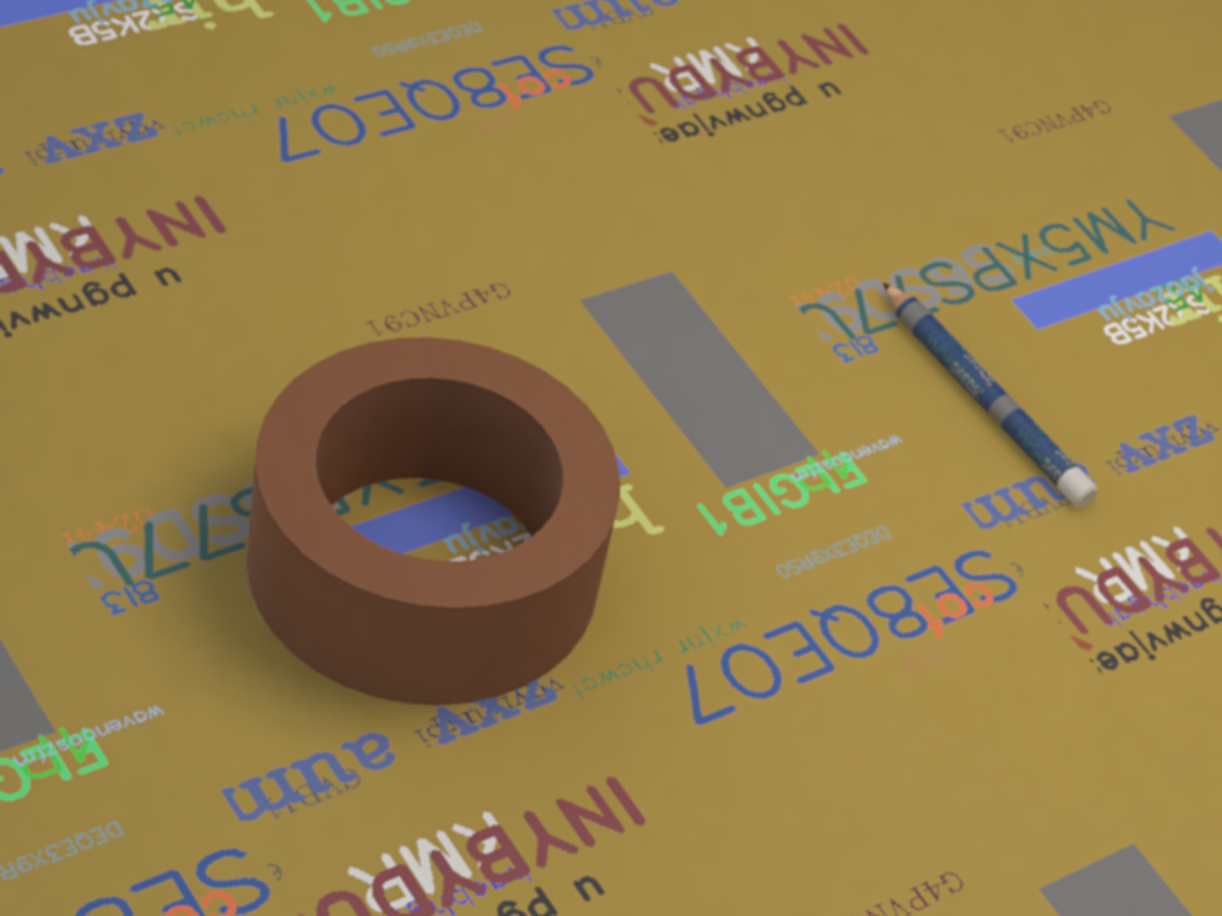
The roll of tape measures 108 mm across.
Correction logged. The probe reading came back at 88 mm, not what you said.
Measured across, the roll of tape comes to 88 mm.
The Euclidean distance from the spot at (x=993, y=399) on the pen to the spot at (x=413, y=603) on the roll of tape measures 207 mm.
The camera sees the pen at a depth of 840 mm.
